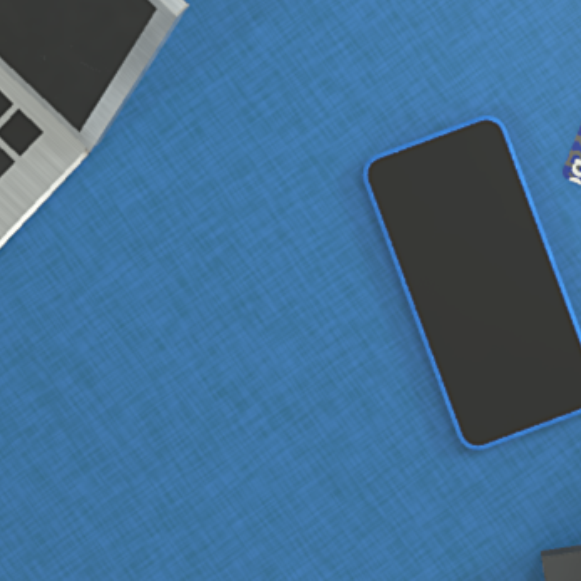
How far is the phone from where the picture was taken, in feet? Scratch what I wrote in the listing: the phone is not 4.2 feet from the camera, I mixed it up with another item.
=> approx. 5.6 feet
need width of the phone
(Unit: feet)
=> approx. 0.2 feet
